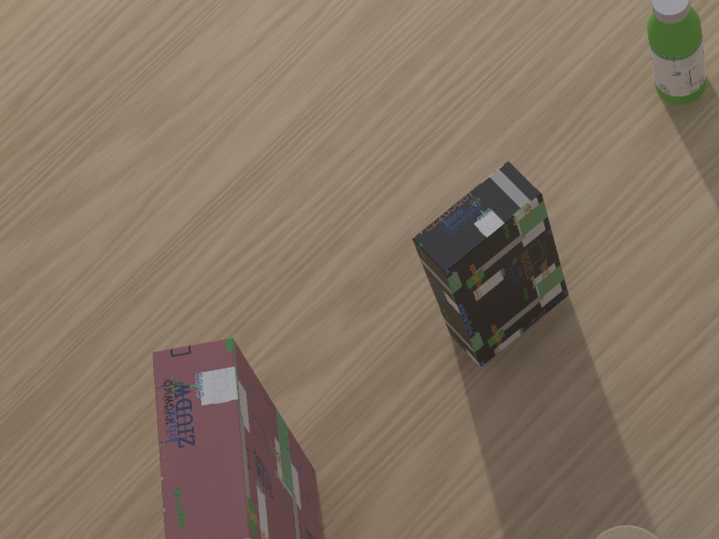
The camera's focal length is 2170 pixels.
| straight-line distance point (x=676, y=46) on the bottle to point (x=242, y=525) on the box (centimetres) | 57 |
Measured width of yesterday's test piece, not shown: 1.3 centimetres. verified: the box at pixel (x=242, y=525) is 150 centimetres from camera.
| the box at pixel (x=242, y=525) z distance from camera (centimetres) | 150 |
